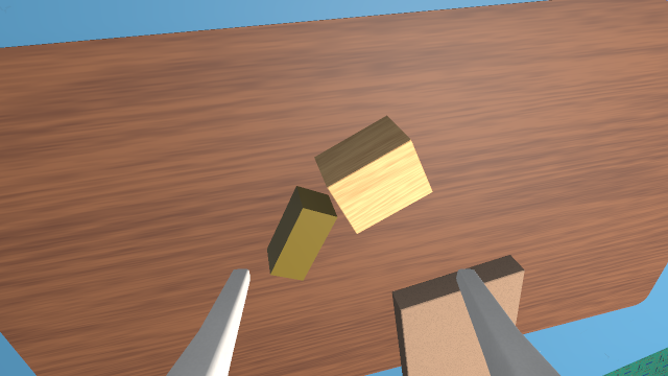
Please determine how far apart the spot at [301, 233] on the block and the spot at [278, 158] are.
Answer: 5.2 centimeters
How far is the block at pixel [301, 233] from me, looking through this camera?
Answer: 24.5 centimeters
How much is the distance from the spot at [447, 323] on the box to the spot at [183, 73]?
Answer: 30.4 centimeters
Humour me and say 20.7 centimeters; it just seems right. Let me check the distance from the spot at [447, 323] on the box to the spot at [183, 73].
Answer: 30.4 centimeters
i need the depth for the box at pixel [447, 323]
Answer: 34.7 centimeters
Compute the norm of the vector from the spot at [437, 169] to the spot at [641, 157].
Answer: 19.7 centimeters
